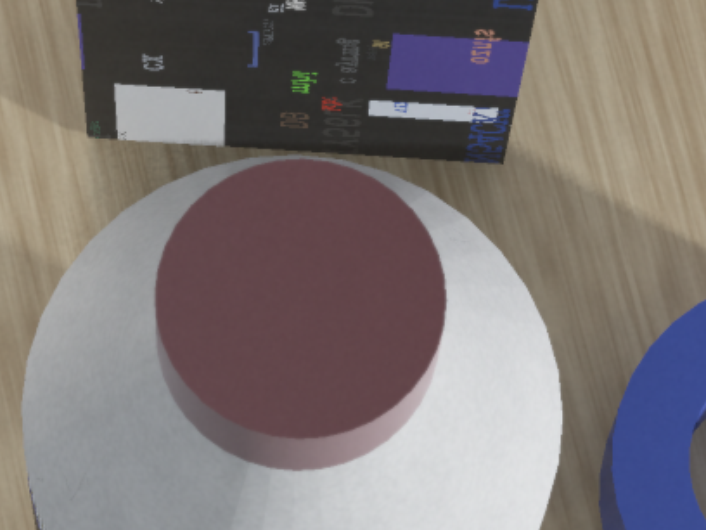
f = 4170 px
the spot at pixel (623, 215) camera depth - 23in
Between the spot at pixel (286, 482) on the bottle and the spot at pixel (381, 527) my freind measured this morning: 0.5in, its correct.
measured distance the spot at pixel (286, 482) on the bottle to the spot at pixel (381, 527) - 0.5in
